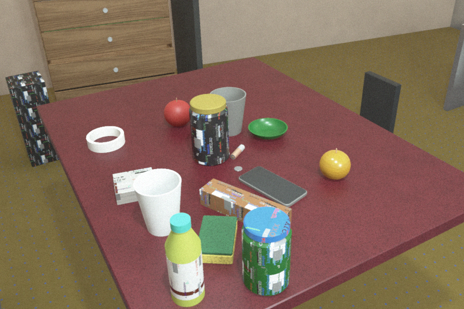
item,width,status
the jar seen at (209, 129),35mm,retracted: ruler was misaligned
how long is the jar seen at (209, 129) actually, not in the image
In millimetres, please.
Roughly 160mm at its longest.

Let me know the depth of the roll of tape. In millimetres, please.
Close to 1123mm.

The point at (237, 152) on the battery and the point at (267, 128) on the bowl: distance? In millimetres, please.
Estimated: 151mm.

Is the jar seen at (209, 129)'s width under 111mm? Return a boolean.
True

